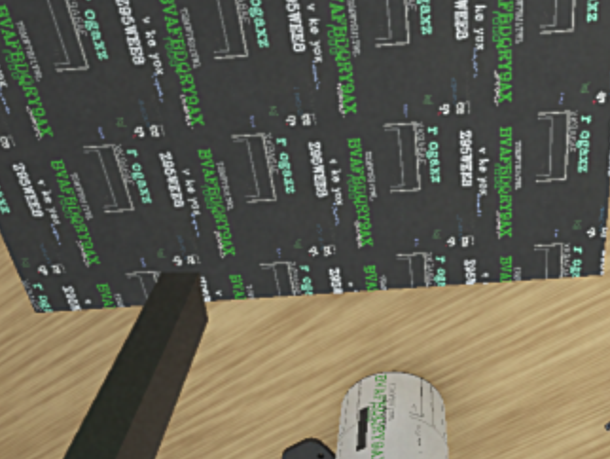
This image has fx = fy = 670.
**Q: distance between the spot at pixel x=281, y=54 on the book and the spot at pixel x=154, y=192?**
2.9 in

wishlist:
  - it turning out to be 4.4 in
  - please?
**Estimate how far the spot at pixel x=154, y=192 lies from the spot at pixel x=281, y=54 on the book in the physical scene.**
2.9 in

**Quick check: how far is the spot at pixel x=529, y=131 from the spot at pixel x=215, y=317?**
6.8 in

